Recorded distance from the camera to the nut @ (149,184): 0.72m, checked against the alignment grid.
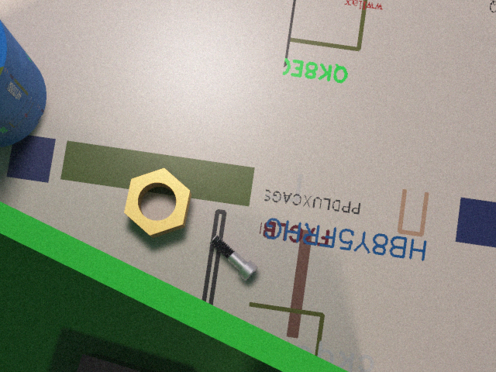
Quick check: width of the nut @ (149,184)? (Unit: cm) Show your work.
Depth = 72.0 cm (from the question)
Edge pixels: (131, 179), (184, 226)
Size in pixels = √((184 − 131)² + (226 − 179)²) = 71 px
Focal length ≈ 1120 px
Physical size = depth × size in pixels ÷ focal length = 72.0 × 71 ÷ 1120 = 4.6 cm
